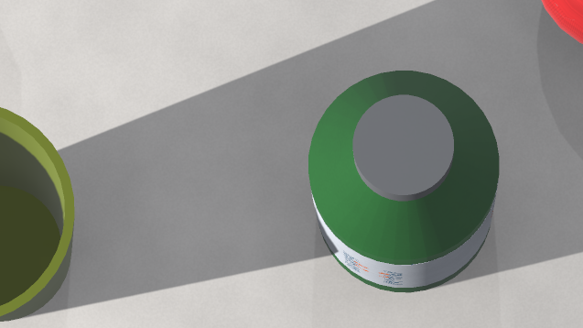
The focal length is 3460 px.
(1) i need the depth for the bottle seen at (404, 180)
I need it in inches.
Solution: 40.2 inches
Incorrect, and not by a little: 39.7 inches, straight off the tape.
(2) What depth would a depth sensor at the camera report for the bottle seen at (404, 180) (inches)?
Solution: 39.7 inches
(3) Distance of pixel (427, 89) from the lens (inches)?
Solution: 41 inches
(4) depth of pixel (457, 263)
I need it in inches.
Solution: 43.2 inches
